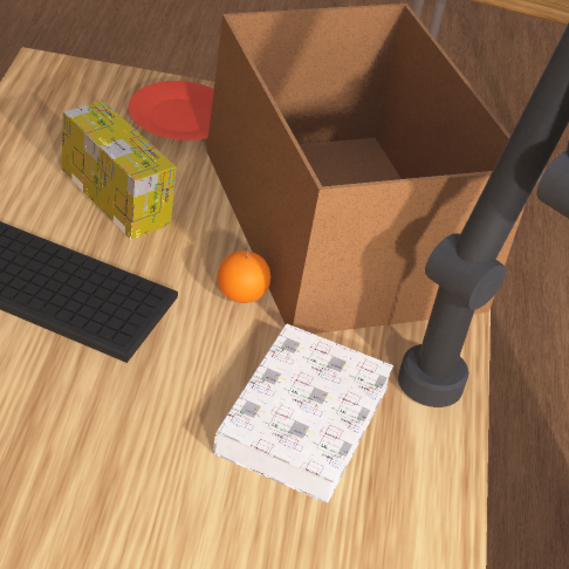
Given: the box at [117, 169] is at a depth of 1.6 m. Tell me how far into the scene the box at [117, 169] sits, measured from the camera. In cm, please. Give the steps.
Distance = 160.0 cm (given)
There's nothing to calculate: the depth is 160.0 cm.
